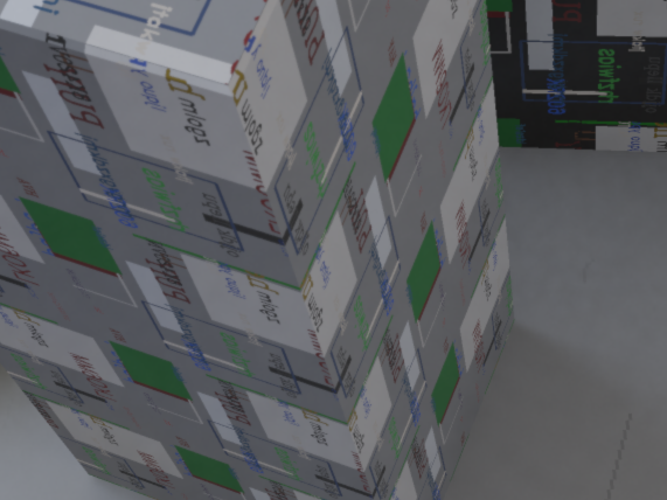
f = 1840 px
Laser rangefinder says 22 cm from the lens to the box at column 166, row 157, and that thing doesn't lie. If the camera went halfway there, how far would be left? 11 cm.
